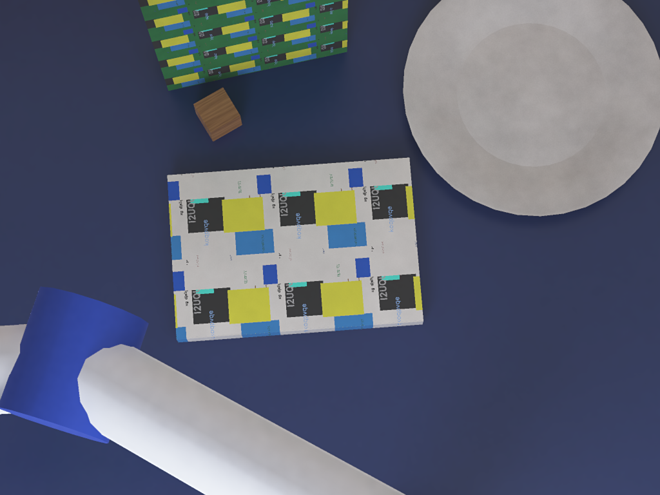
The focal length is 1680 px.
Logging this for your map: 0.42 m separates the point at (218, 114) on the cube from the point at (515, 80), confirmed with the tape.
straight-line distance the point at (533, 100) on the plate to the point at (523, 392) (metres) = 0.41
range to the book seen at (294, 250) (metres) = 2.29
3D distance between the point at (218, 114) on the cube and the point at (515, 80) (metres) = 0.42
